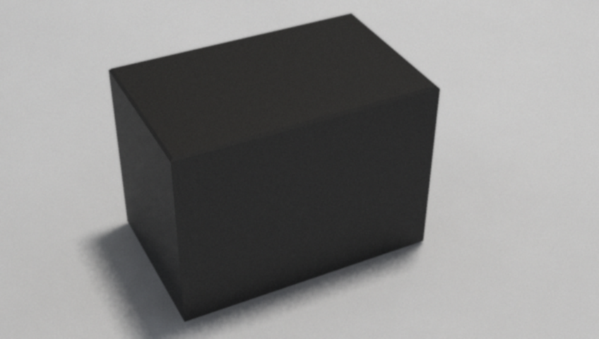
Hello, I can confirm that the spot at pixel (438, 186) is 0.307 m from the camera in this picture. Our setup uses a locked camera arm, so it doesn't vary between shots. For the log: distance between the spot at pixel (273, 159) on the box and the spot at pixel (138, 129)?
0.036 m
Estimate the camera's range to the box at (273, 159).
0.24 m
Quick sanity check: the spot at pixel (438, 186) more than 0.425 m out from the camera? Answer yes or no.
no
